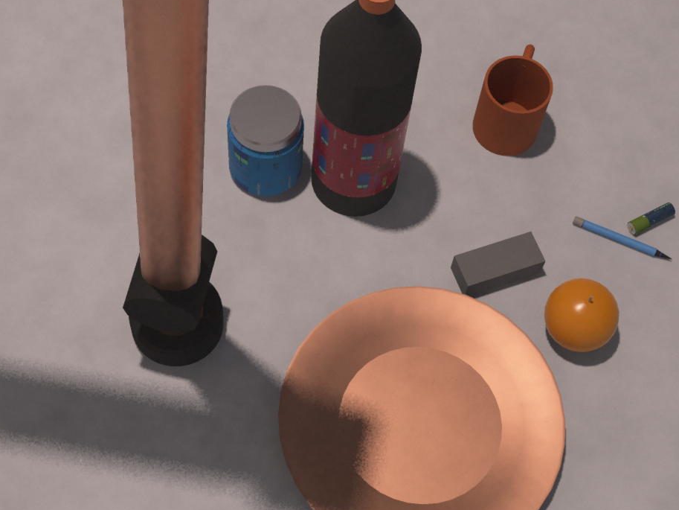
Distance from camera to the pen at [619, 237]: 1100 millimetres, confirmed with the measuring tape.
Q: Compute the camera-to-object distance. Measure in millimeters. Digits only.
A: 1100
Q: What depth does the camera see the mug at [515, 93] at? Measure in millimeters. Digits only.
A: 1148
